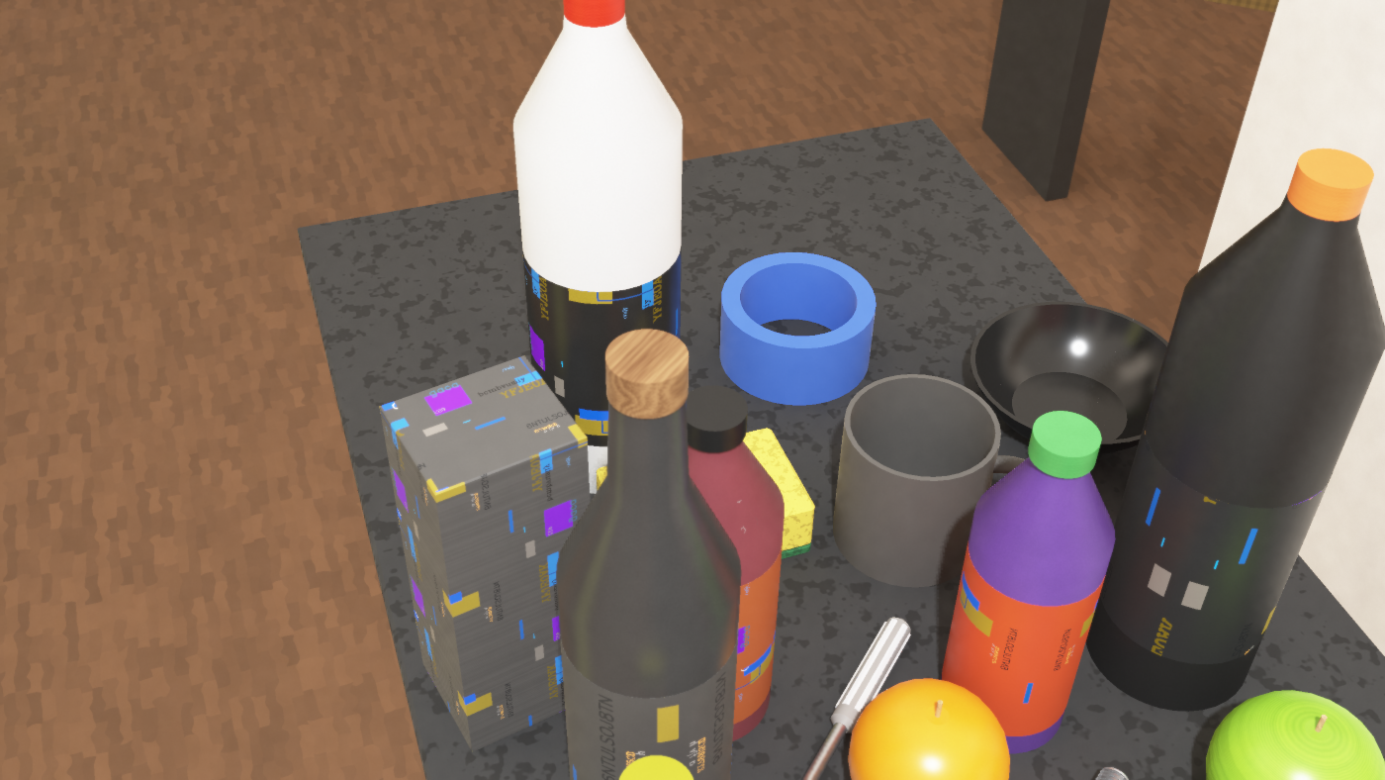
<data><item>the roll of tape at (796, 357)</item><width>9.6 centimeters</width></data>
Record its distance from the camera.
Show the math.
Physical size = 9.6 cm (given)
Edge pixels: (720, 323), (871, 333)
Size in pixels = √((871 − 720)² + (333 − 323)²) = 151 px
Focal length ≈ 1500 px
Distance = focal length × physical size / size in pixels = 1500 × 9.6 / 151 = 95.4 cm
